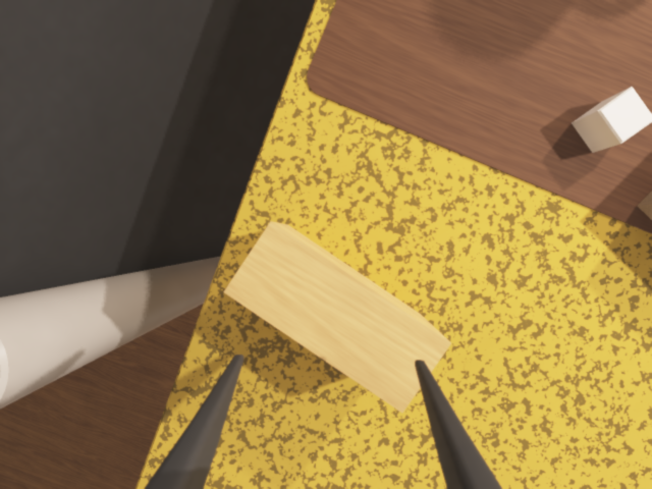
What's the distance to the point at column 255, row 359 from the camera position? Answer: Maybe 26.6 centimeters.
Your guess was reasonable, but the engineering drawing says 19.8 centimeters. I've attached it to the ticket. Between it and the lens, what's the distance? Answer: From what you told me, 19.8 centimeters.
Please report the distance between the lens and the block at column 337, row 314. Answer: The depth is 14.3 centimeters.
